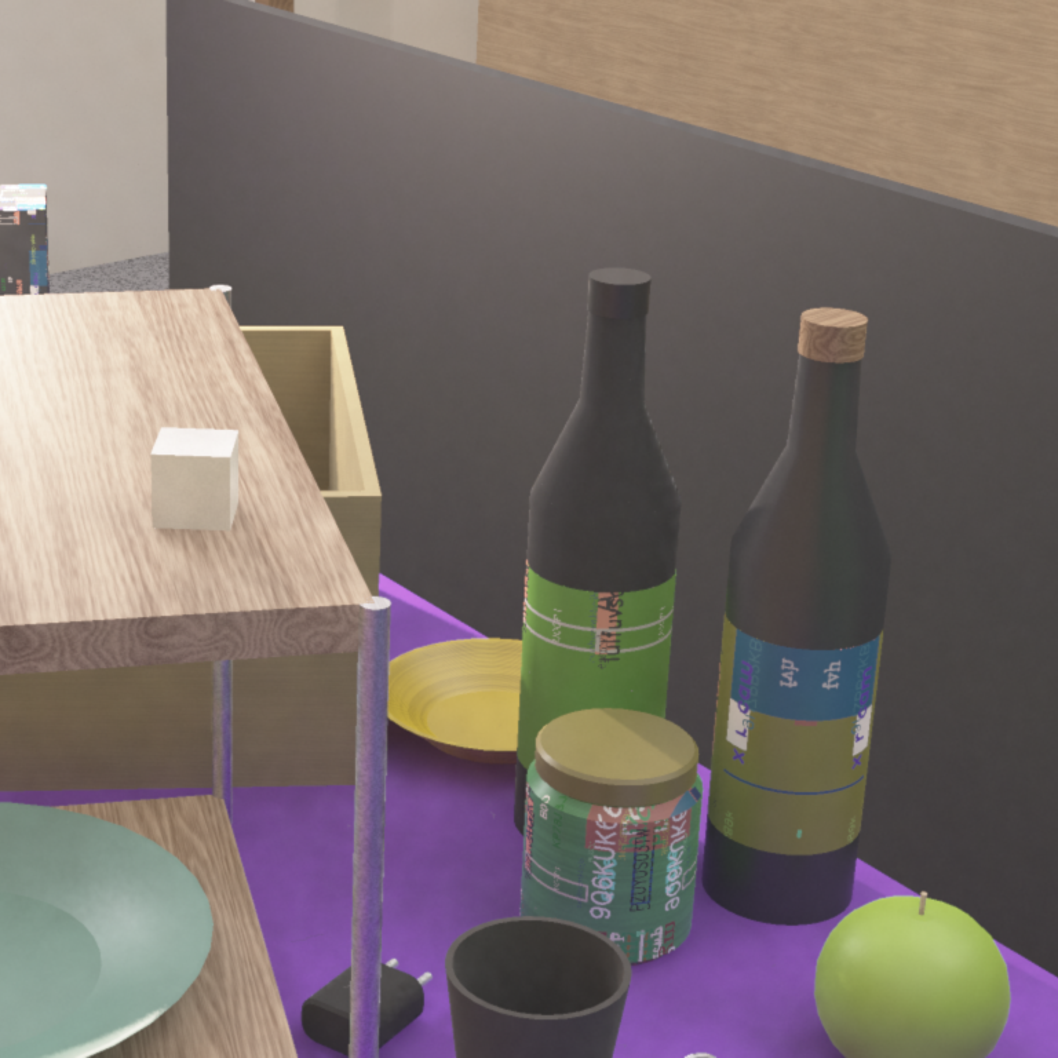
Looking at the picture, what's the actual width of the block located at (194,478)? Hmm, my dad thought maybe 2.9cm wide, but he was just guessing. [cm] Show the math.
Distance from the camera ≈ 81.0 cm
Edges: (152, 478), (237, 478)
Size in pixels = 237 - 152 = 85 px
Focal length ≈ 2290 px
Actual size = distance from the camera × size in pixels / focal length = 81.0 × 85 / 2290 = 3.0 cm
